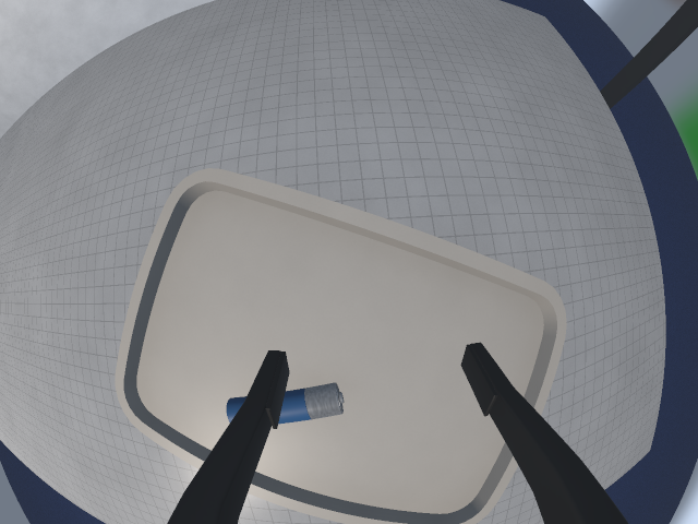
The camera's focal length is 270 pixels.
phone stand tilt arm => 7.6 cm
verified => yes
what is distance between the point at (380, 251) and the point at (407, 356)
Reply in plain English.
roughly 4.9 cm
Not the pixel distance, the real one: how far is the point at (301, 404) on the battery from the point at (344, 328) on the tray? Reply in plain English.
About 3.8 cm.
